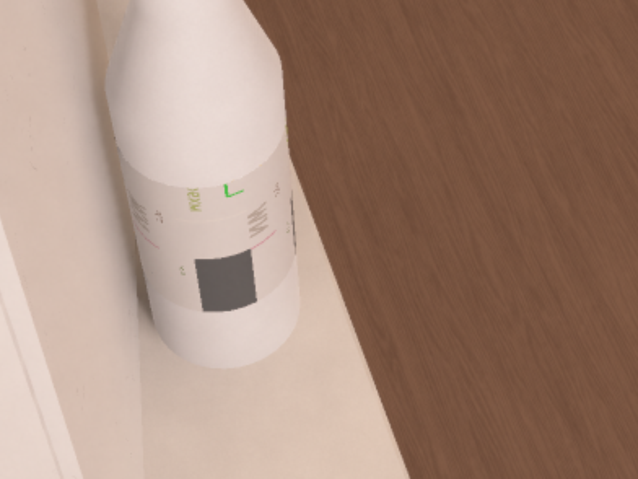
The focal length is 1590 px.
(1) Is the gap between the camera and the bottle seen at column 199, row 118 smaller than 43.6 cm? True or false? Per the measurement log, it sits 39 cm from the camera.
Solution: True.
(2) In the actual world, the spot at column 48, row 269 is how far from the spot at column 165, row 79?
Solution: 9.5 cm.
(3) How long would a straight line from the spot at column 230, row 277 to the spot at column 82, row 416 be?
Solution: 11.5 cm.
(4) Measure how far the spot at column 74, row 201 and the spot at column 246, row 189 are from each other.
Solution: 7 cm.
